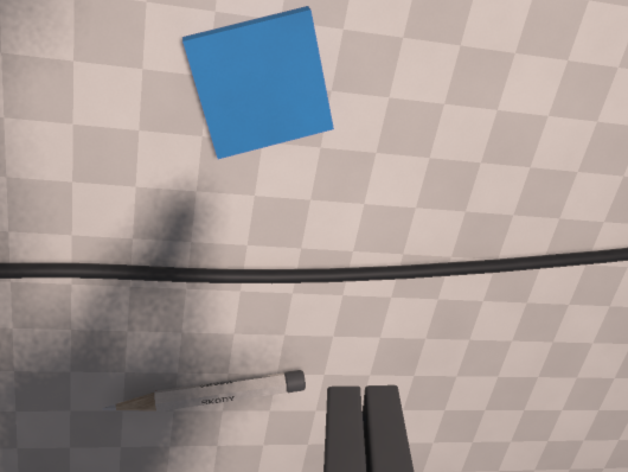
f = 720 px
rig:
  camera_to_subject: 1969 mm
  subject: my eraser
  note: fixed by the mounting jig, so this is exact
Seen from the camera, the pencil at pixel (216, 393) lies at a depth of 362 mm.
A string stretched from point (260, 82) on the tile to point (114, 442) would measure 209 mm.
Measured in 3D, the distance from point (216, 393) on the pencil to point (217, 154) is 128 mm.
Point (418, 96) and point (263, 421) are 193 mm apart.
